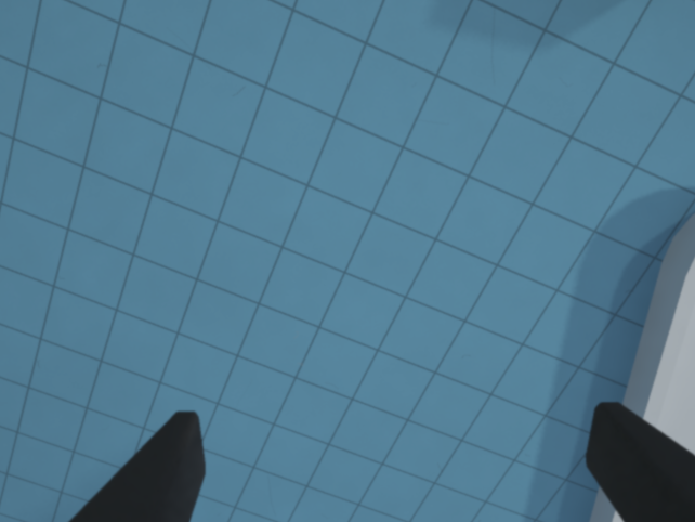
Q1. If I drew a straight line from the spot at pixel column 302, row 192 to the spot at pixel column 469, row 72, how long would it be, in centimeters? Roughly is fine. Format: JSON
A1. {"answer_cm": 6}

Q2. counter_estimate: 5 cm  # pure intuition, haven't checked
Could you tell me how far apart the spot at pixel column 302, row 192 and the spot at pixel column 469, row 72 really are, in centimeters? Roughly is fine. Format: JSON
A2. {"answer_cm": 6}

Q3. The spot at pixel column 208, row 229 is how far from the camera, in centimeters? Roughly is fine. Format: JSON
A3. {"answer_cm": 17}

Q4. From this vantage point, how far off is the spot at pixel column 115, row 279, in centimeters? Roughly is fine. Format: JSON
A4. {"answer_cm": 18}

